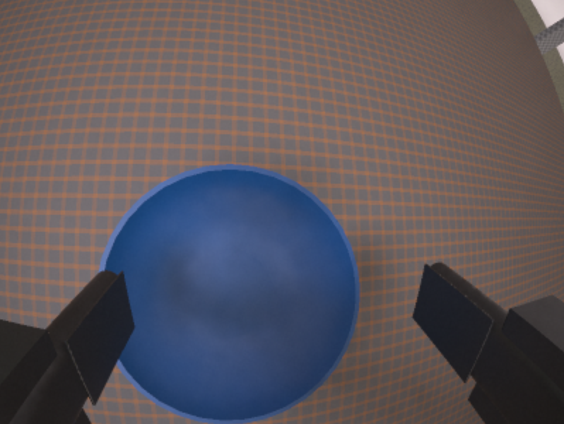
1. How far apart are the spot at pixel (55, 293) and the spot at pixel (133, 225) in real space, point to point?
3.3 in.
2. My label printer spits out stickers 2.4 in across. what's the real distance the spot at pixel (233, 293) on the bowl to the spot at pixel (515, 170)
15.2 in.
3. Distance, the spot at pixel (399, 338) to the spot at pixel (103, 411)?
9.3 in.
